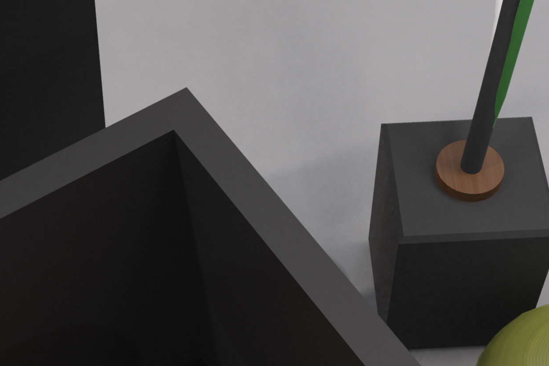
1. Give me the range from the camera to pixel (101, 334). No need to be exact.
The depth at pixel (101, 334) is 16 inches.
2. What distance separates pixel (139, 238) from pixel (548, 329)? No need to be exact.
A string stretched from pixel (139, 238) to pixel (548, 329) would measure 6 inches.
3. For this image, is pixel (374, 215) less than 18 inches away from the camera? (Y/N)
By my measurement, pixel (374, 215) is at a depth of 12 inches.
Y
